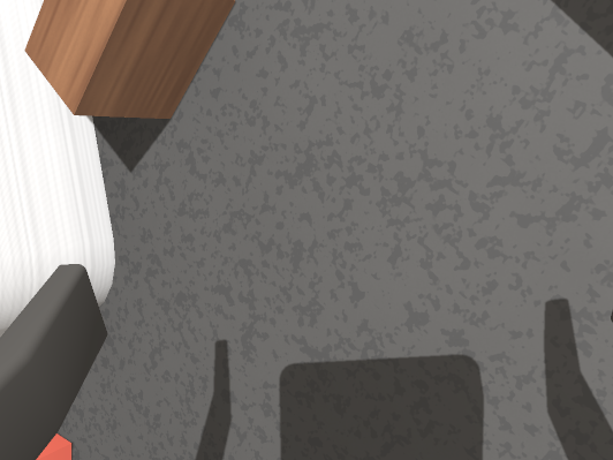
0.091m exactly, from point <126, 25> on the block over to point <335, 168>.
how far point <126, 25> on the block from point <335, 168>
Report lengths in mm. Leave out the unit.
91
